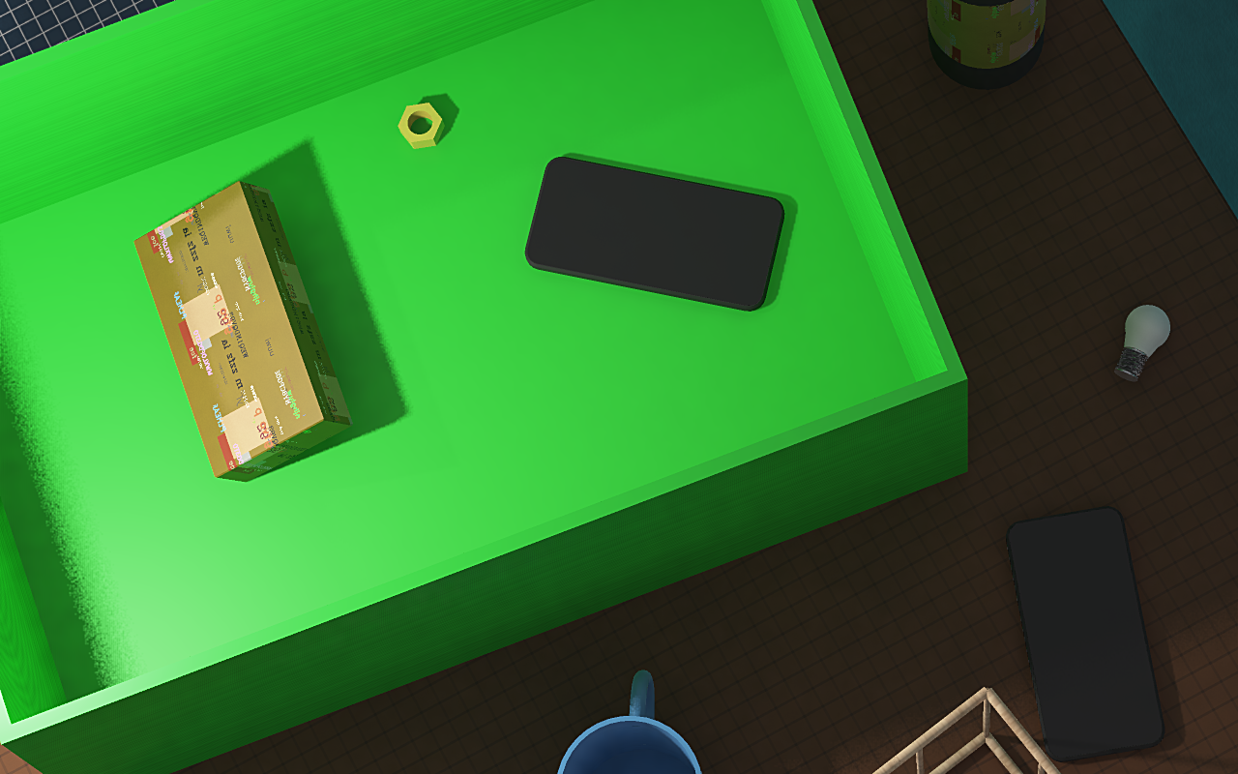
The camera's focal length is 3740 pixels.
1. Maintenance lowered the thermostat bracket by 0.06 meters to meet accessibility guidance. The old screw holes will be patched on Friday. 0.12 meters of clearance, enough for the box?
Yep
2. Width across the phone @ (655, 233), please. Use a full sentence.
The width across the phone @ (655, 233) works out to 0.08 meters.
